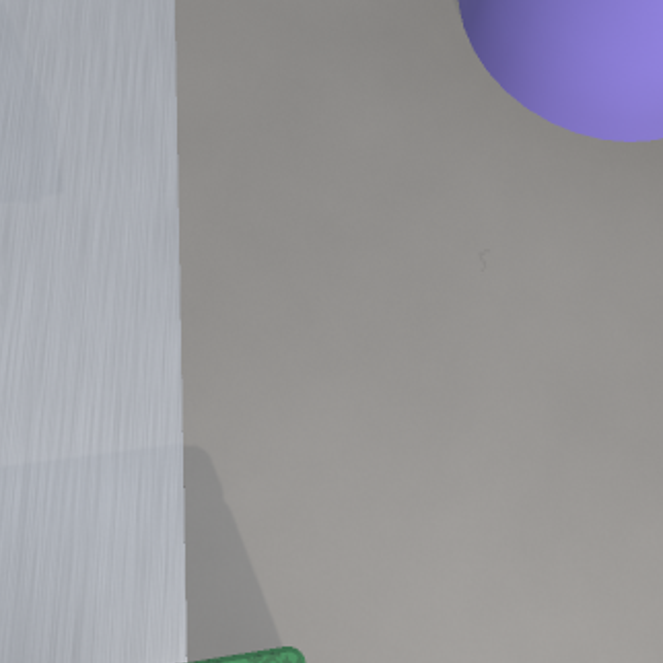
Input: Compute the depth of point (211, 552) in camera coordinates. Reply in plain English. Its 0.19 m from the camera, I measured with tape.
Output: The stated value is 0.19 m.
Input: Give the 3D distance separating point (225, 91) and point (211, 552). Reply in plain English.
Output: I get 0.094 m.
